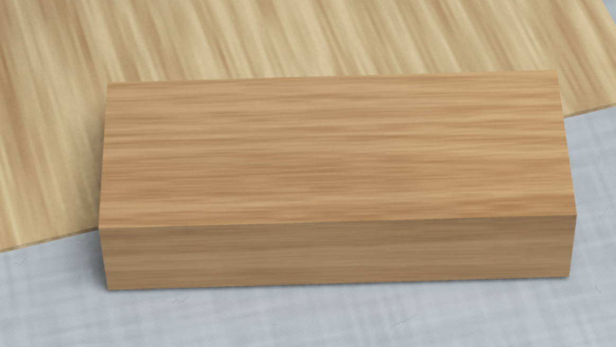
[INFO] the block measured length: 5 in
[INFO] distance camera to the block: 20 in
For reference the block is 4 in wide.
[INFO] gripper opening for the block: 4 in
